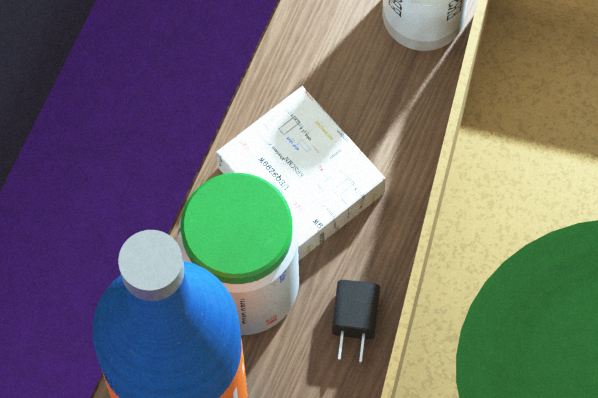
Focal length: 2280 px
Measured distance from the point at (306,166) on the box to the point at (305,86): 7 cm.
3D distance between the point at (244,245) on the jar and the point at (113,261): 92 cm
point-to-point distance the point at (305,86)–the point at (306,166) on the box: 7 cm
